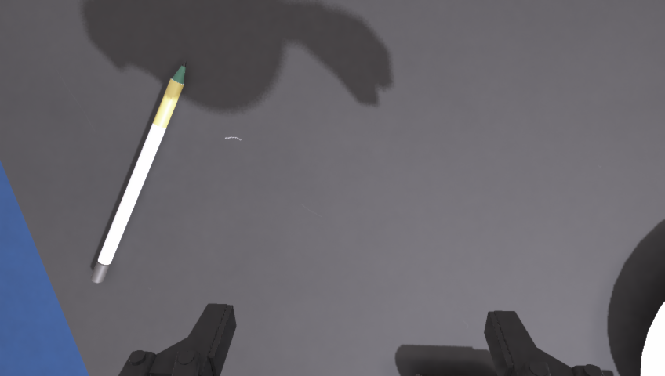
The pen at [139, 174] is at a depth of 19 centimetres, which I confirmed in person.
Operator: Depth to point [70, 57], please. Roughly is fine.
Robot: It's 19 centimetres away.
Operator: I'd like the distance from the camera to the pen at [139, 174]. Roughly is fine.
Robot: 19 centimetres.
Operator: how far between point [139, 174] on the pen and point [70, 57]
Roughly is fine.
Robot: I get 6 centimetres.
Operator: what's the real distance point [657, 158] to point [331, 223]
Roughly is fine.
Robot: I get 13 centimetres.
